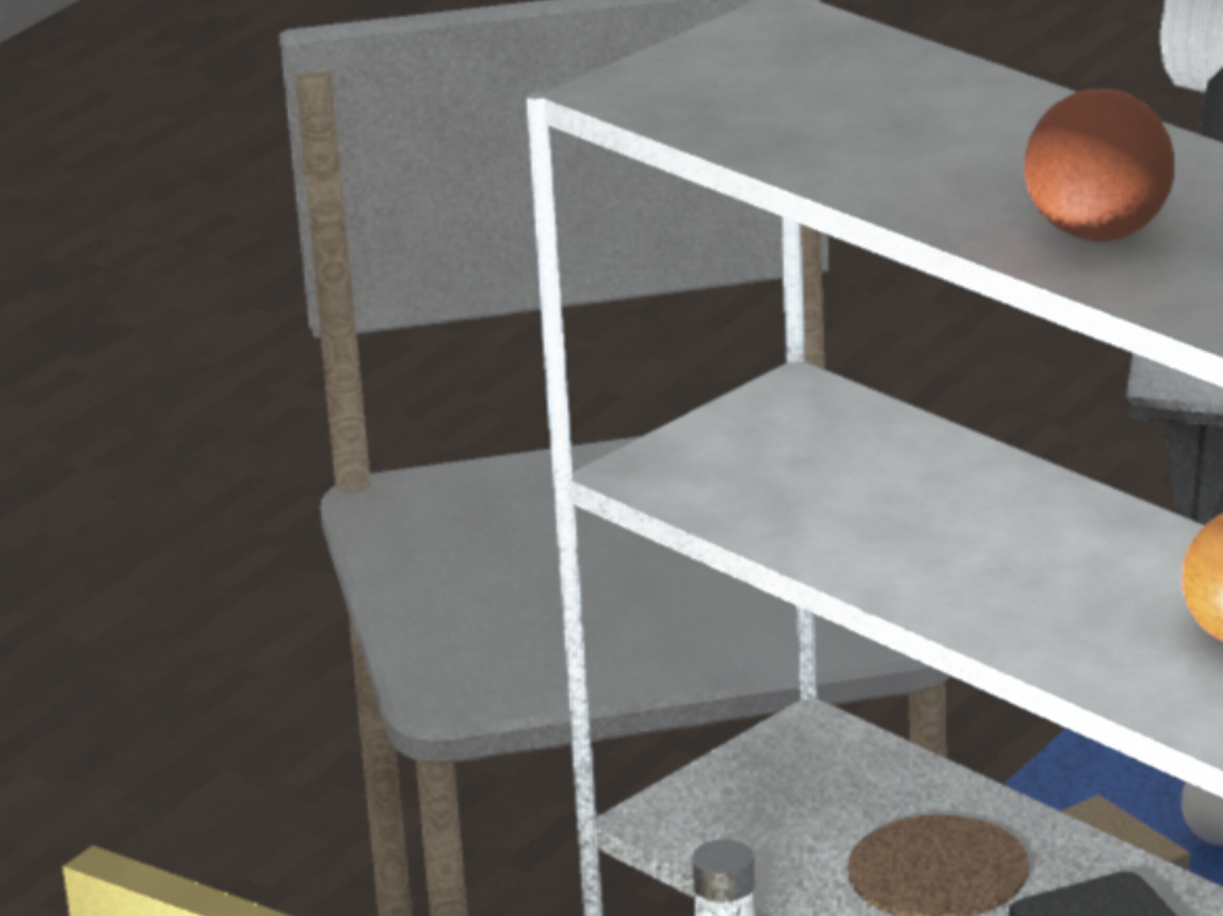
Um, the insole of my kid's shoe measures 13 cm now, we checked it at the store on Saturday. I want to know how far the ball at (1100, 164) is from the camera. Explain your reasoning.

Physical size ≈ 6.4 cm
Edge pixels: (1026, 164), (1173, 164)
Size in the image = 1173 − 1026 = 147 px
Focal length ≈ 4620 px
Depth = focal length × physical size / size in the image = 4620 × 6.4 / 147 = 201.1 cm
